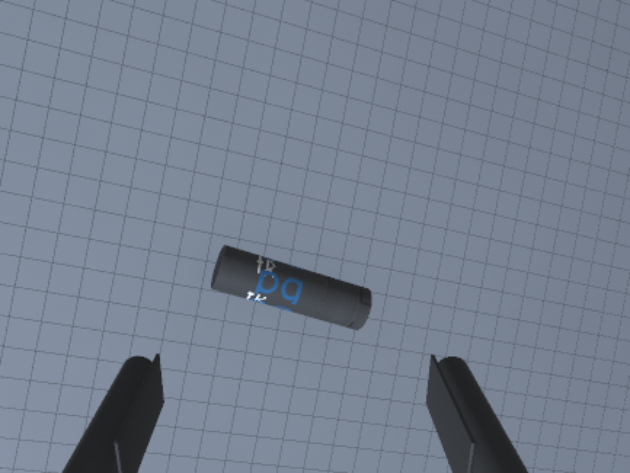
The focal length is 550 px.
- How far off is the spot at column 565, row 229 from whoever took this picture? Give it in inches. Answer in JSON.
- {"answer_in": 8.3}
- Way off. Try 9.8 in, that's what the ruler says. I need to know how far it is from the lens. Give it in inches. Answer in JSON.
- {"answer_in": 9.8}
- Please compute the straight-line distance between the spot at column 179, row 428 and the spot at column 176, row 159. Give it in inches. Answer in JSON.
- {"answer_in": 4}
